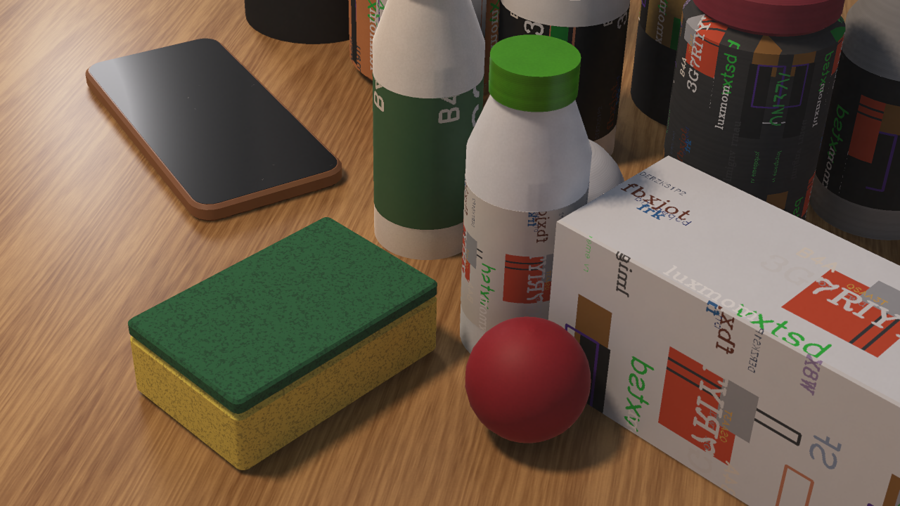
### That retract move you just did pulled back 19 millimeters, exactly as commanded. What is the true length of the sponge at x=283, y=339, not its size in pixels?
approximately 99 millimeters

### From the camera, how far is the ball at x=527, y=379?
approximately 443 millimeters

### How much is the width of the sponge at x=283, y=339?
approximately 67 millimeters

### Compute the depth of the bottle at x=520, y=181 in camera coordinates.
approximately 453 millimeters

